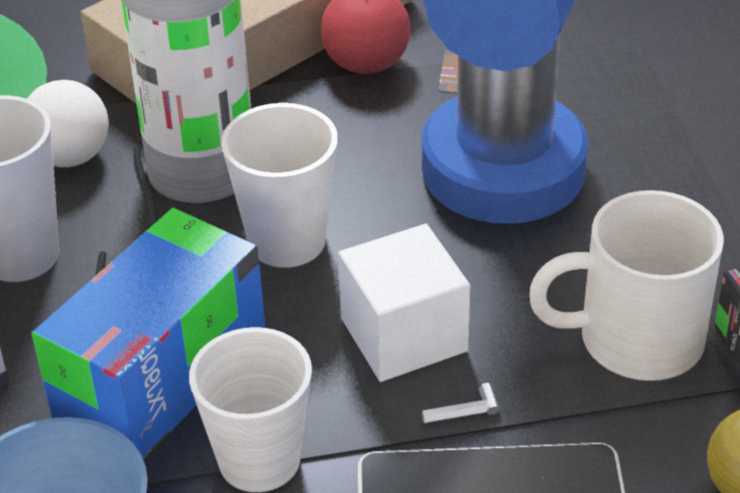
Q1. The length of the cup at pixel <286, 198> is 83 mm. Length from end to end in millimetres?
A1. 83 mm

